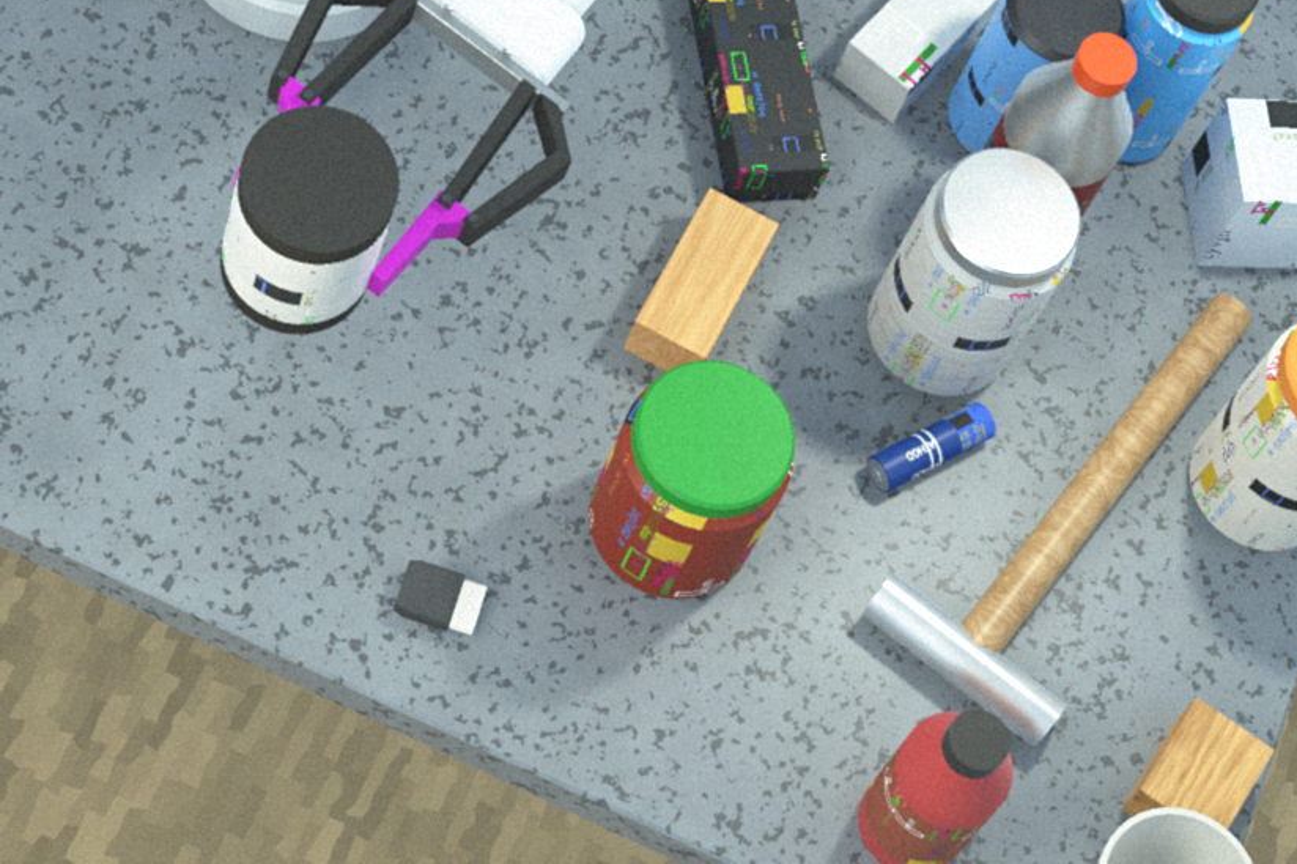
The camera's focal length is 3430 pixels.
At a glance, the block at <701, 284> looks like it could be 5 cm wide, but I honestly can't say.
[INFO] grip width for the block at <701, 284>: 4 cm
